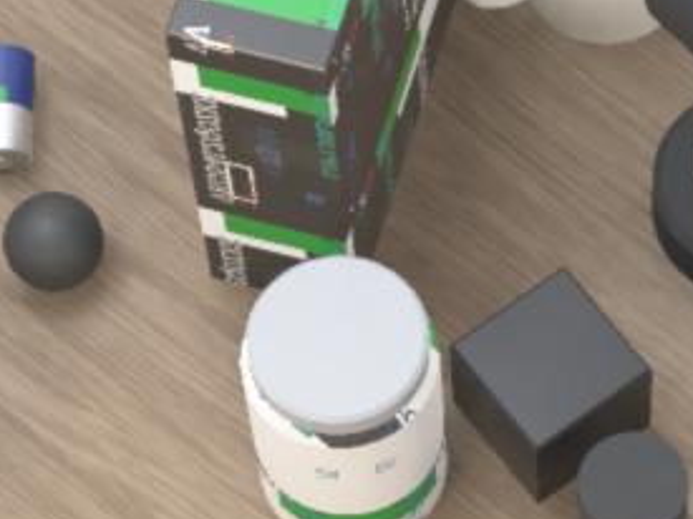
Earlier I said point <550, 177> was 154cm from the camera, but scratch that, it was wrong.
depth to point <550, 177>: 177cm
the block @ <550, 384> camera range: 166cm
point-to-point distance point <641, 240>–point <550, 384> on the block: 12cm
